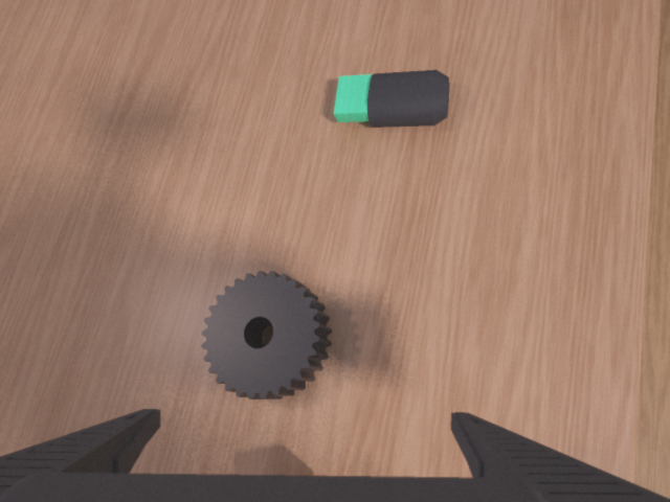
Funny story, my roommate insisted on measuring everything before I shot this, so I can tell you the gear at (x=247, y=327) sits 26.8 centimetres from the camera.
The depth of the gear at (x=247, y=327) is 26.8 centimetres.
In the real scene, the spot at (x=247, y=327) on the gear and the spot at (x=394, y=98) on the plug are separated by 15.9 centimetres, point to point.
